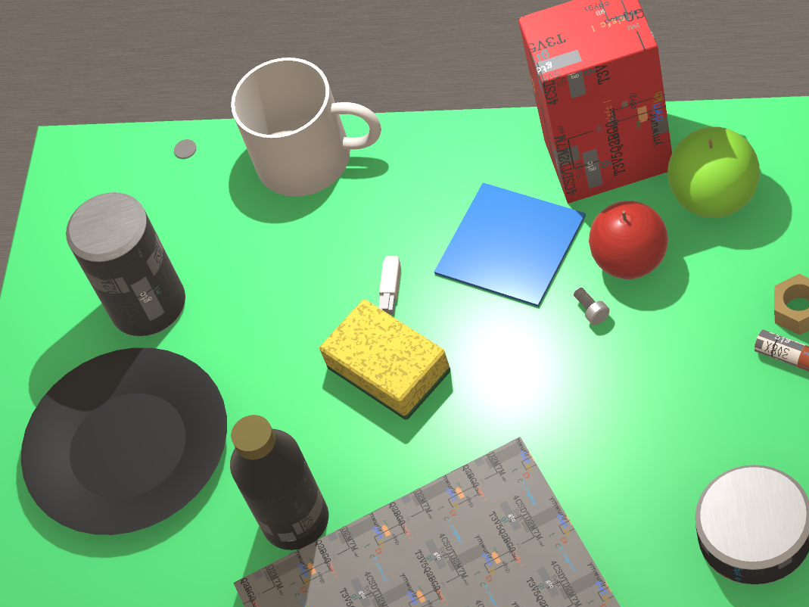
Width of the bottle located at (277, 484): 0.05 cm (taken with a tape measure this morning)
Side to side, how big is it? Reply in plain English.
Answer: It looks closer to 0.05 m, so I'd double-check that 0.05 cm.
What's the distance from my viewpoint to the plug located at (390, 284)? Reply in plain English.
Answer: Somewhere near 1.73 m.
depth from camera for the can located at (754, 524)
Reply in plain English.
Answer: It's about 1.54 m away.
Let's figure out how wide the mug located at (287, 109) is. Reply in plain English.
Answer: About 0.12 m.
